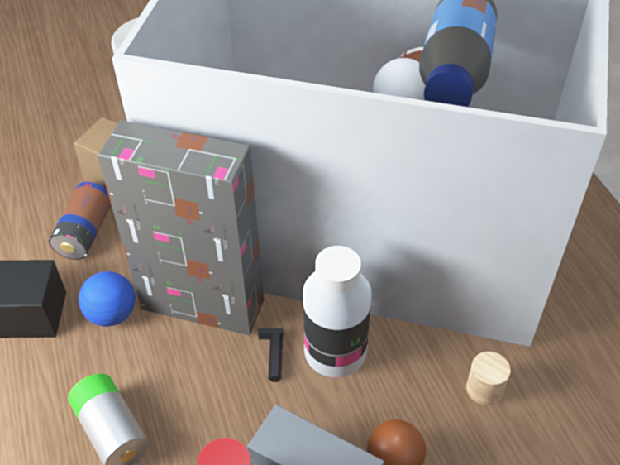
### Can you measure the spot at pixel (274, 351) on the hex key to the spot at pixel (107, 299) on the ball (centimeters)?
13.2 cm

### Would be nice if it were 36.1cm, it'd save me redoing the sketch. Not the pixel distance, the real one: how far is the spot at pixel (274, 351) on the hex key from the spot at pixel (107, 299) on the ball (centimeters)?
13.2 cm

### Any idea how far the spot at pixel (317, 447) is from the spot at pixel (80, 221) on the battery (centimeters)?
28.8 cm

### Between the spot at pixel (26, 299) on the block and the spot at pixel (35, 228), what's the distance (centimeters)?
11.9 cm

